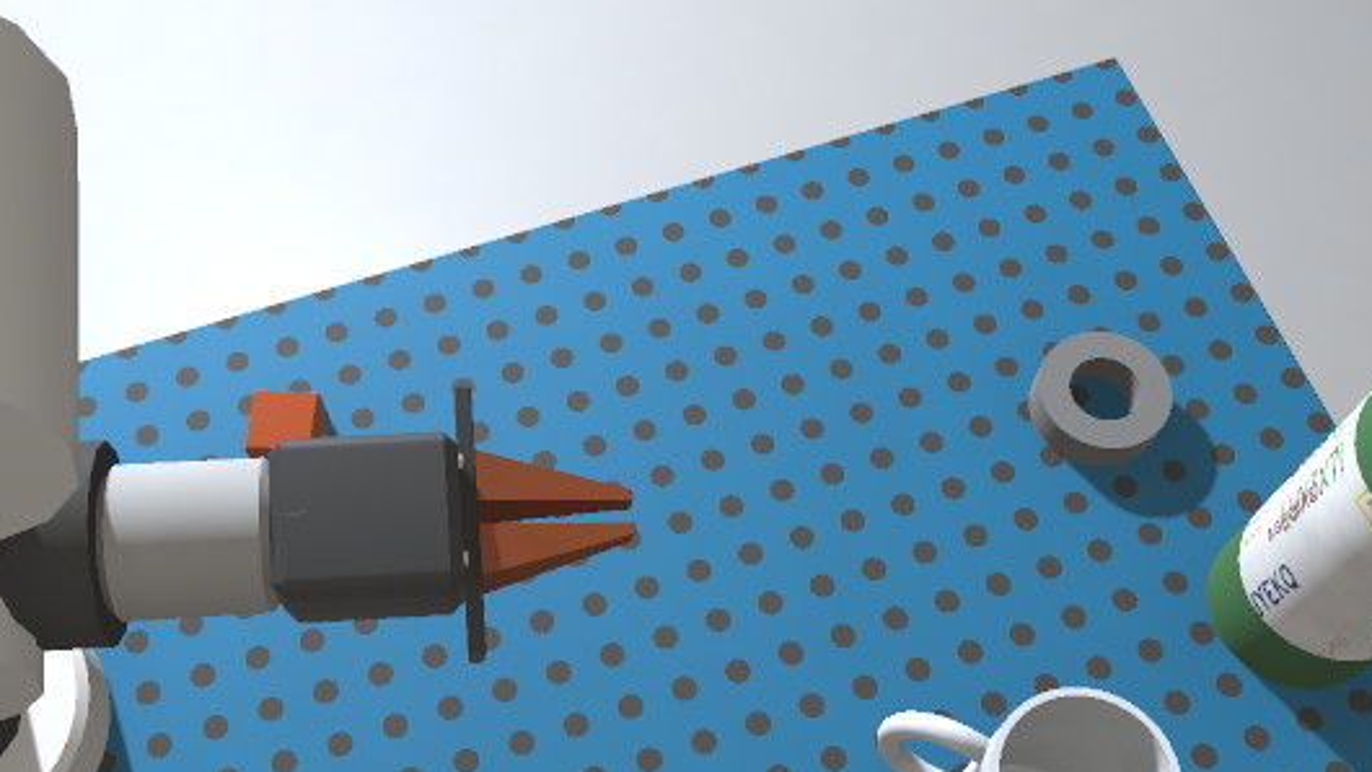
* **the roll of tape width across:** 5.7 cm
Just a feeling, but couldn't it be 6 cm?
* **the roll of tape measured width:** 5.7 cm
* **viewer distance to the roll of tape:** 69.4 cm
